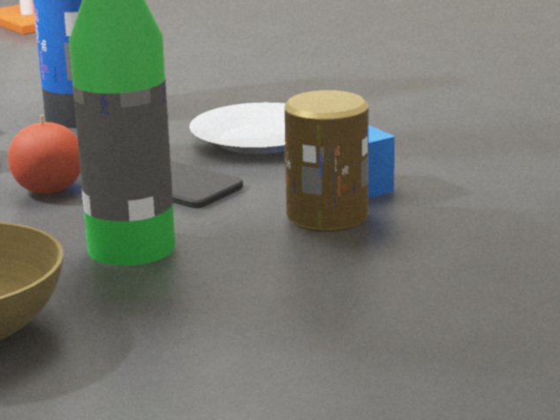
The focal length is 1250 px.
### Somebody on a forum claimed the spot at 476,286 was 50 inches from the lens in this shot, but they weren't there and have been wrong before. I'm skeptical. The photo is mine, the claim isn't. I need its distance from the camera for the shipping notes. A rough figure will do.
Approximately 39 inches

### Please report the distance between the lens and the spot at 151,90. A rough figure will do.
Approximately 39 inches

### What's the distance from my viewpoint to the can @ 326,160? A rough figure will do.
Approximately 42 inches

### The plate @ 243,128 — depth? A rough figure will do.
Approximately 54 inches

